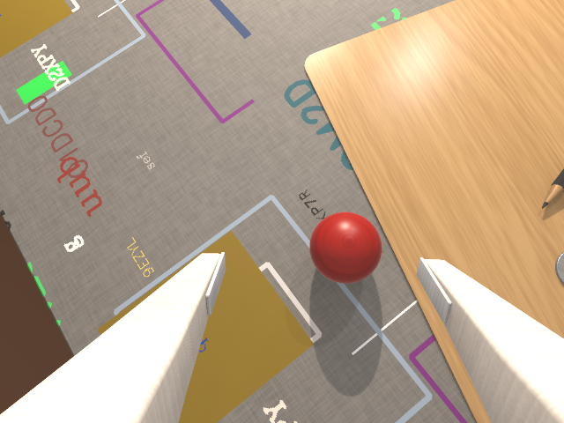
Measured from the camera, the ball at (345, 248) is 0.183 m away.
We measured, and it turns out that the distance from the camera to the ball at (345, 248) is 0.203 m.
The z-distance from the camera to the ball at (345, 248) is 0.203 m.
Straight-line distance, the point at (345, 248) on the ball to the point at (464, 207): 0.11 m.
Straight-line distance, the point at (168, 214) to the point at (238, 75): 0.135 m.
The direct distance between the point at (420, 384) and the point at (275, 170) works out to 0.182 m.
